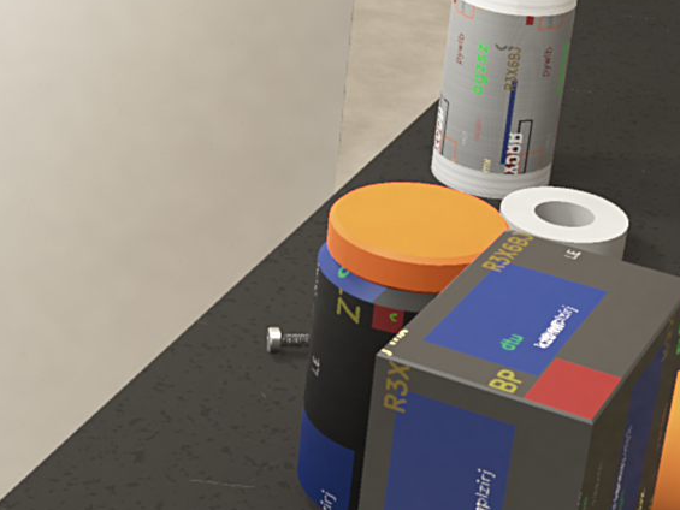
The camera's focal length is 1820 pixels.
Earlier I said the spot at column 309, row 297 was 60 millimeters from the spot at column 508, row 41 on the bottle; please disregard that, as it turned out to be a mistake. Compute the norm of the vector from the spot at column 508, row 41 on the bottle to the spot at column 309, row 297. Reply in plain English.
As the crow flies, the spot at column 508, row 41 on the bottle to the spot at column 309, row 297 is 190 millimeters.

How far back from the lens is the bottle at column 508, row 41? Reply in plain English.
The range from the camera to the bottle at column 508, row 41 is 965 millimeters.

